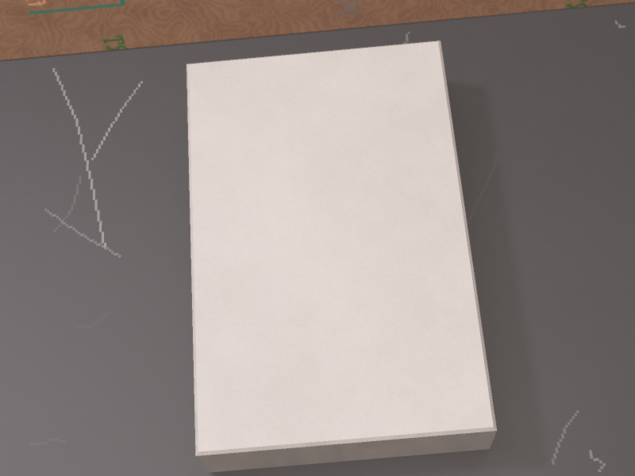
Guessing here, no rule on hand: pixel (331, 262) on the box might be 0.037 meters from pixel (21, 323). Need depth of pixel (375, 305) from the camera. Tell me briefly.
The z-distance from the camera to pixel (375, 305) is 0.268 meters.
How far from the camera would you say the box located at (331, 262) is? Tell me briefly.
The camera sees the box located at (331, 262) at a depth of 0.273 meters.
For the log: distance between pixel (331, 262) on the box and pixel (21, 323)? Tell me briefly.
Straight-line distance, pixel (331, 262) on the box to pixel (21, 323): 0.091 meters.
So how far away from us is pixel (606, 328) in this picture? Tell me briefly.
The distance from the camera to pixel (606, 328) is 0.284 meters.
